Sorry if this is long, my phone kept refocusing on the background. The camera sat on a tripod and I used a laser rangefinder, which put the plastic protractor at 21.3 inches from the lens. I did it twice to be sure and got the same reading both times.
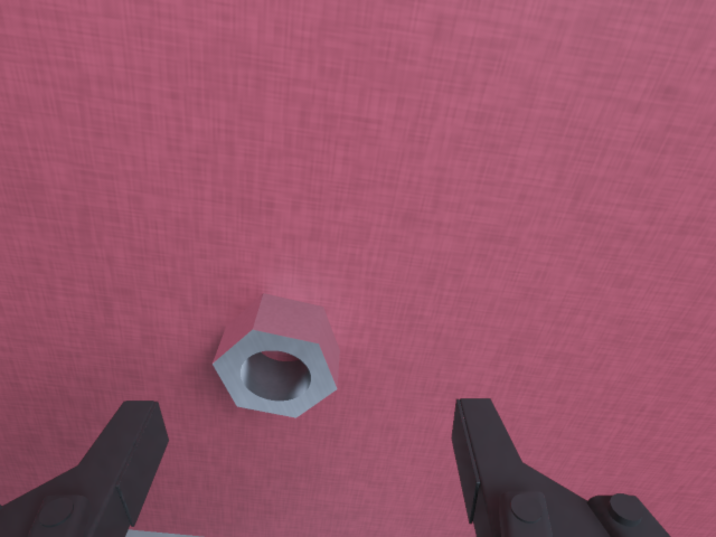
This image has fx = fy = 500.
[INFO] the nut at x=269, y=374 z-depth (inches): 7.5
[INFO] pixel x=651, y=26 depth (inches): 5.1
